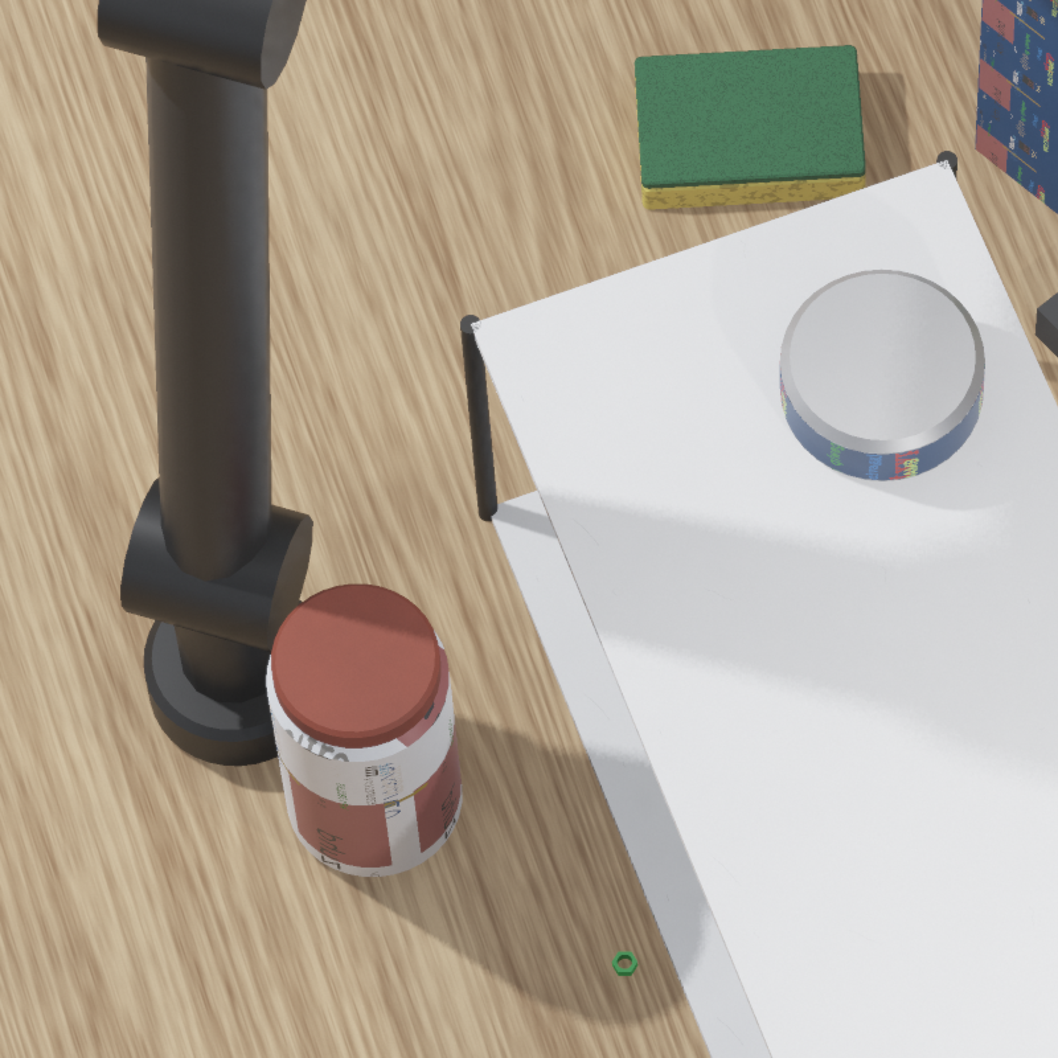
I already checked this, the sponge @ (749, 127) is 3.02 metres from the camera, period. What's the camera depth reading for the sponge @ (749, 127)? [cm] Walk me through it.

Distance = 302.0 cm (your figure)
No estimate is needed, so the answer is 302.0 cm.
